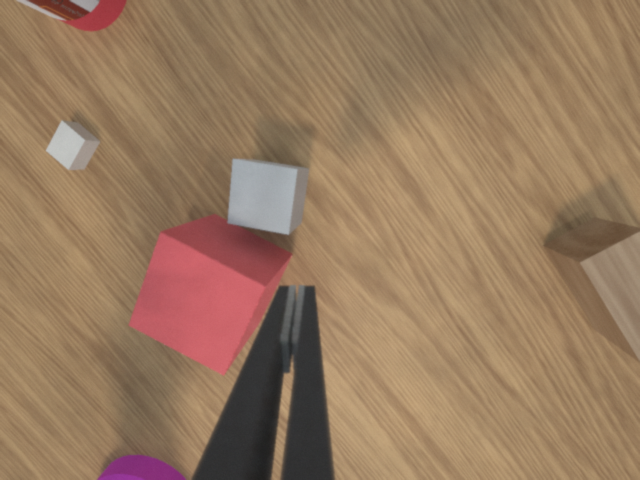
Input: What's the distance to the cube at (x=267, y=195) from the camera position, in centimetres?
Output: 16.1cm.
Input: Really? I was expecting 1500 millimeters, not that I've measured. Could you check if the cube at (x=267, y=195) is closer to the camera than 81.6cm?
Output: Yes.
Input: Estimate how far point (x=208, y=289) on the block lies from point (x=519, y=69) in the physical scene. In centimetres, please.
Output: 19.1cm.
